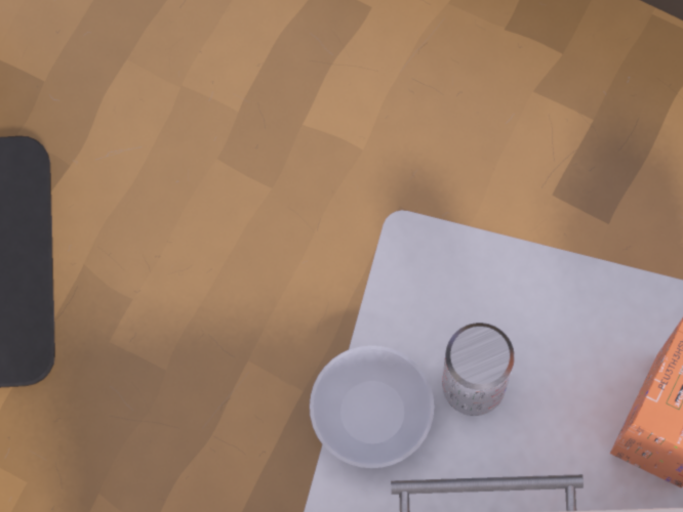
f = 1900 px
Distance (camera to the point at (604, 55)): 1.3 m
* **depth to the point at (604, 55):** 1.3 m
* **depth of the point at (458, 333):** 1.2 m
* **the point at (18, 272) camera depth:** 1.3 m
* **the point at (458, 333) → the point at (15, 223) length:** 0.3 m
